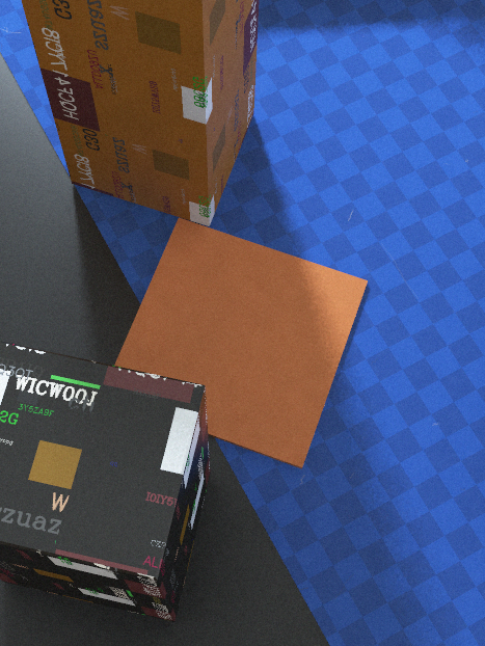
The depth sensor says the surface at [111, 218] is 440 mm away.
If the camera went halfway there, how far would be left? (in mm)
220 mm
